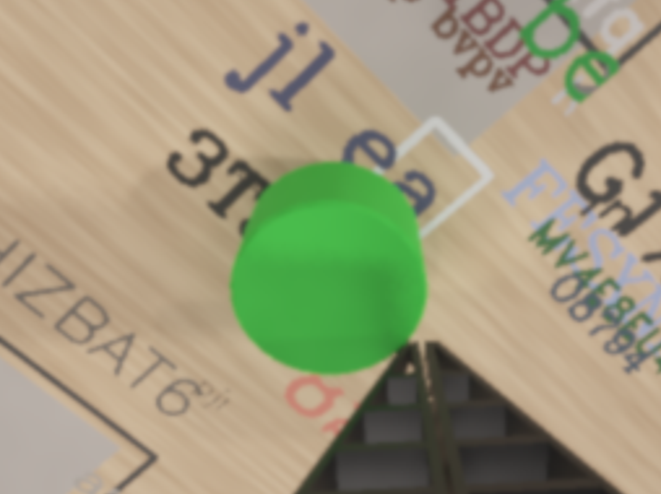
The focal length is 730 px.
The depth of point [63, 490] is 206 millimetres.
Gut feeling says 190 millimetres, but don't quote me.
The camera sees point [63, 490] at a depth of 206 millimetres.
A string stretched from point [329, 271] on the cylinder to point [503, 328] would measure 56 millimetres.
